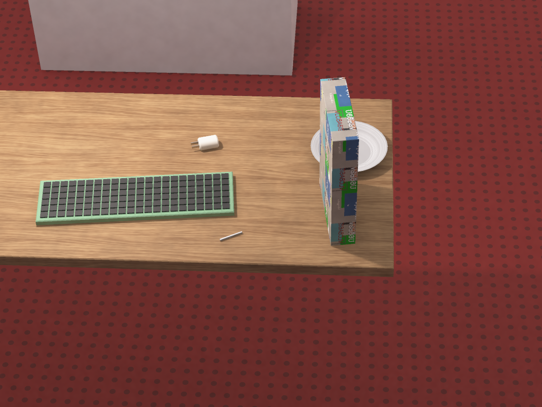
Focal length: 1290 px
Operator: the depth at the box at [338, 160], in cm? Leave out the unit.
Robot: 260
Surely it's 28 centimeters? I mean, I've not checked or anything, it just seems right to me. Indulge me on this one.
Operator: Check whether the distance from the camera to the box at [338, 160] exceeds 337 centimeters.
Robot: no
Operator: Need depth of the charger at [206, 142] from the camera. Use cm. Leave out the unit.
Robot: 298
